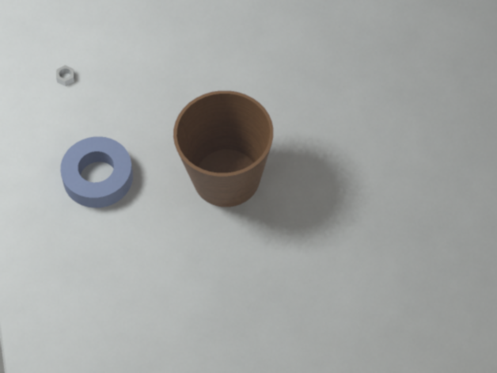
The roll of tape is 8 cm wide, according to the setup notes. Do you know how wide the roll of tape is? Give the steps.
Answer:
Real size: about 8.0 cm (your figure)
There's nothing to calculate: the width is 8.0 cm.
